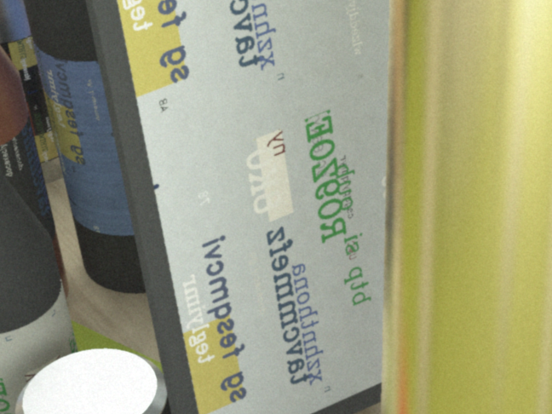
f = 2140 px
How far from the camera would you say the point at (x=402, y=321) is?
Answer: I'd estimate 593 mm.
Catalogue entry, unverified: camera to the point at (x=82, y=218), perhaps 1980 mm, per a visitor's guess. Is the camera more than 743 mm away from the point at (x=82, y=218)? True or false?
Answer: true
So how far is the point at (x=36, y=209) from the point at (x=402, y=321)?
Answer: It's about 560 mm.
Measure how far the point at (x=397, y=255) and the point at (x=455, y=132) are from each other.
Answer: I'd say 54 mm.
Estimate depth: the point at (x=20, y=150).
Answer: That's 1106 mm.
